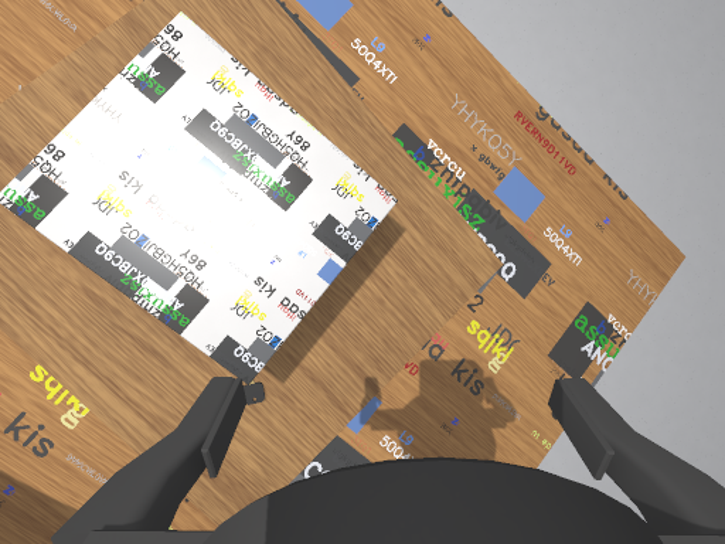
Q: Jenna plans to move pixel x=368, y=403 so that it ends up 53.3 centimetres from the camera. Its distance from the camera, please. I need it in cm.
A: Its depth is about 35.9 centimetres.
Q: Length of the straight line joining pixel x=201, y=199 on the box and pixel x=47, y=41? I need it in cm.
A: Roughly 23.5 centimetres in a straight line.
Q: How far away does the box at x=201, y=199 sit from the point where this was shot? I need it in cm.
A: Estimated at 26.6 centimetres.
